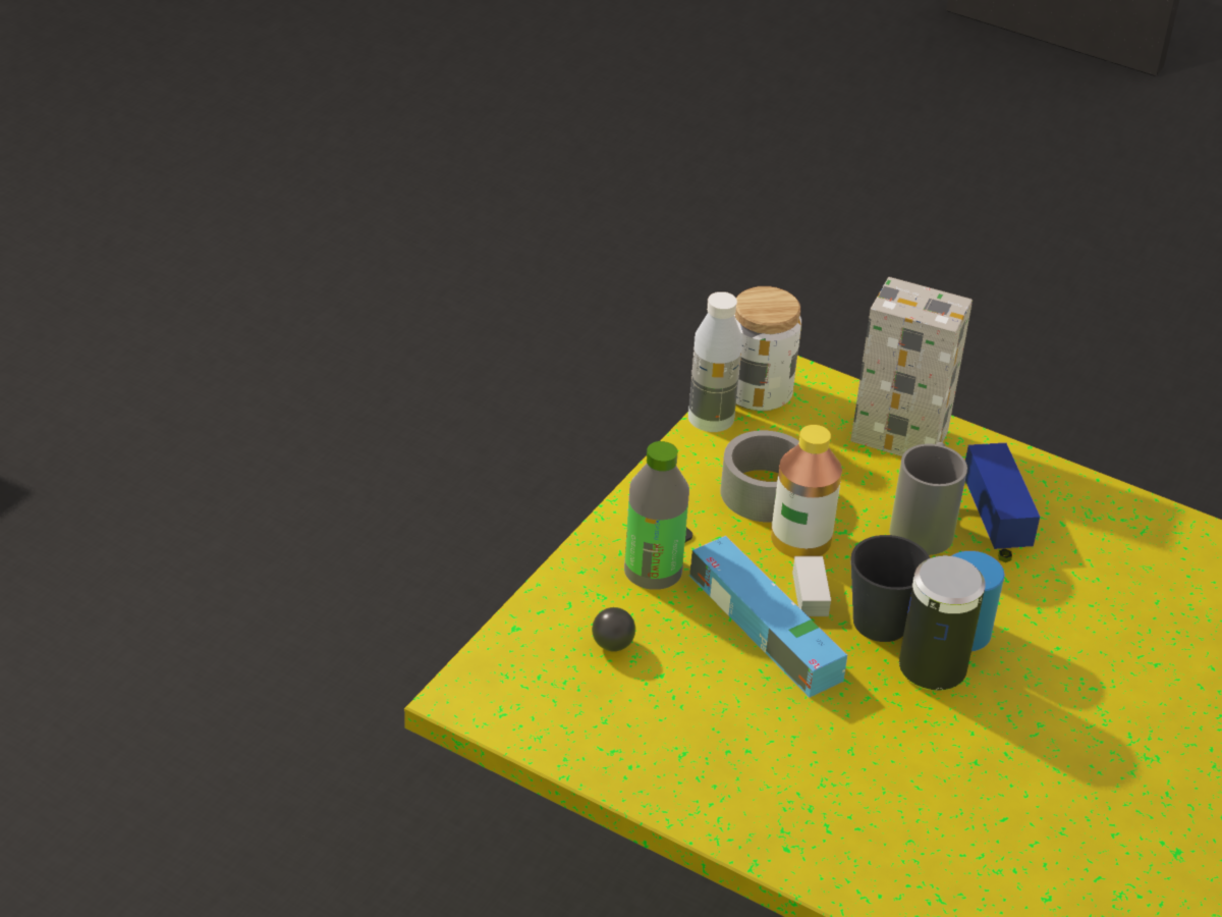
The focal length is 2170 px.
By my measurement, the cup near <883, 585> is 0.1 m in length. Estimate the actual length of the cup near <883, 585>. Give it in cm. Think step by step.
True size = 10.0 cm (given)
There's nothing to calculate: the length is 10.0 cm.
